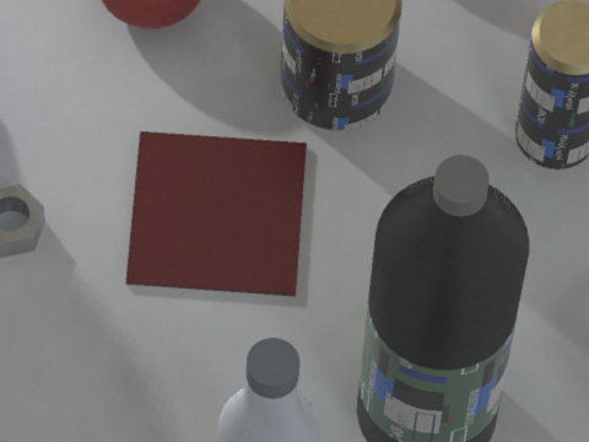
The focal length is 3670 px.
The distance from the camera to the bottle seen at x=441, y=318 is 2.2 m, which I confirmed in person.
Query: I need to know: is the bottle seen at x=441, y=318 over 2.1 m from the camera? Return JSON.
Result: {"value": true}
